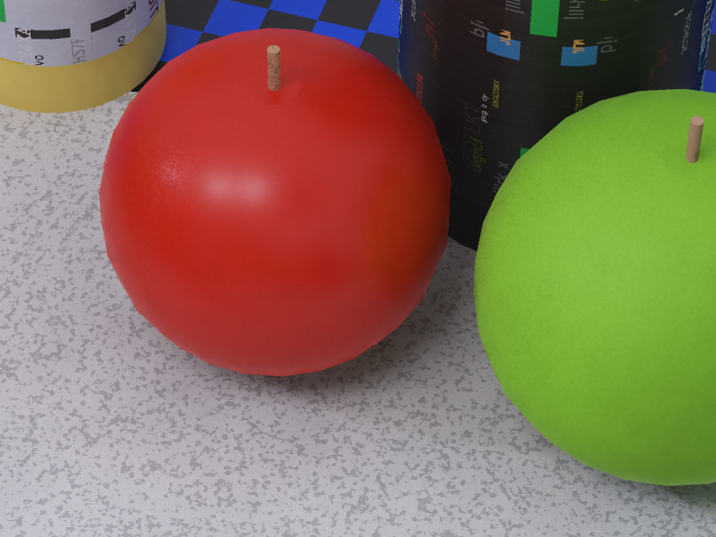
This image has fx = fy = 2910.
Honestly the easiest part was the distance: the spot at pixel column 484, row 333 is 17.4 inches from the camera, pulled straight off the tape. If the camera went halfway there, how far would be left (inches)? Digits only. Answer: 8.7
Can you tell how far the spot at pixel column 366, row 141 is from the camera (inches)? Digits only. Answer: 17.3
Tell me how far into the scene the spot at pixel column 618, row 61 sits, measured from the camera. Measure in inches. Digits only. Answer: 17.8
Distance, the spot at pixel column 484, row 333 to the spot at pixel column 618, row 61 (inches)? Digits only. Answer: 1.9
